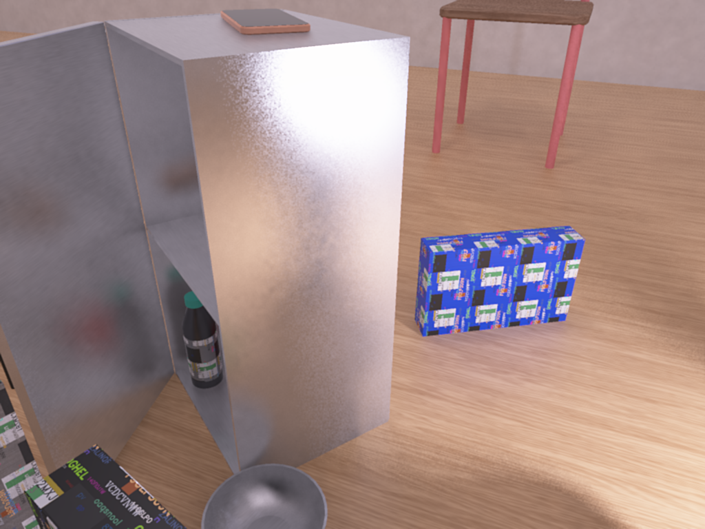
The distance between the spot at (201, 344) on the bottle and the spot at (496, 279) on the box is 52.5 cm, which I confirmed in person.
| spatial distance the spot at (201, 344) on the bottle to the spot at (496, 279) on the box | 52.5 cm. |
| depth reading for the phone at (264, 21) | 62.6 cm. |
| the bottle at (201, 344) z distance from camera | 87.6 cm. |
